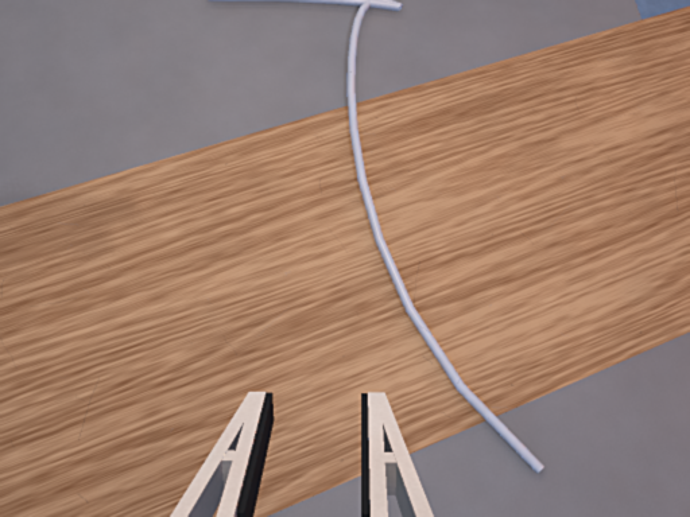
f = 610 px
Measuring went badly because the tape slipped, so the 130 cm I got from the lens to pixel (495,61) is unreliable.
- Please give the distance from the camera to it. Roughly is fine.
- I'd estimate 42 cm.
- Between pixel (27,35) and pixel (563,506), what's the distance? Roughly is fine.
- Looks like 43 cm.
